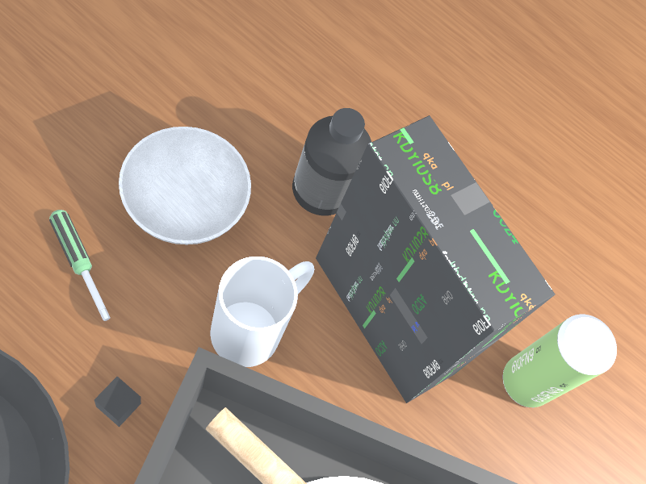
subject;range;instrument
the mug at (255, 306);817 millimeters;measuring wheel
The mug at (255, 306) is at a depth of 817 millimeters.
